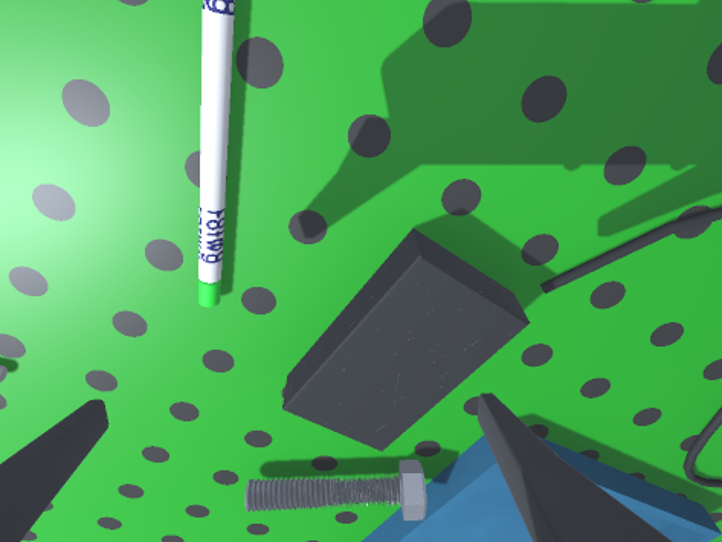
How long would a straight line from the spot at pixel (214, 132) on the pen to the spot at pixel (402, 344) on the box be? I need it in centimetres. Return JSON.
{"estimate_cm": 9.9}
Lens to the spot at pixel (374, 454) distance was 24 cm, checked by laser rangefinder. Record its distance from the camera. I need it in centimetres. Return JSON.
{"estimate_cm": 24}
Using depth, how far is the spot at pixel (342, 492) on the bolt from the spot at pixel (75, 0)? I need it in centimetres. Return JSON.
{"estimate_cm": 23.3}
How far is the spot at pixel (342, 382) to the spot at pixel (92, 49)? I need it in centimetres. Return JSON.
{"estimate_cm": 14.2}
